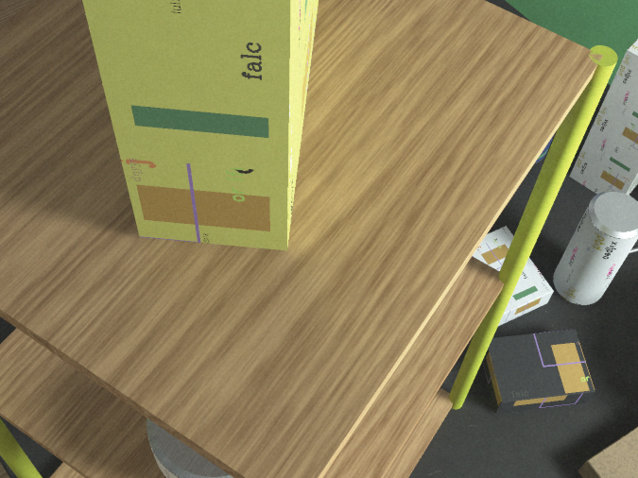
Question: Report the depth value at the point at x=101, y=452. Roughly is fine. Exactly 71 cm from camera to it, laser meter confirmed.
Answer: 71 cm

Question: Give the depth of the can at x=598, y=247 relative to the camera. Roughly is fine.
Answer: 103 cm

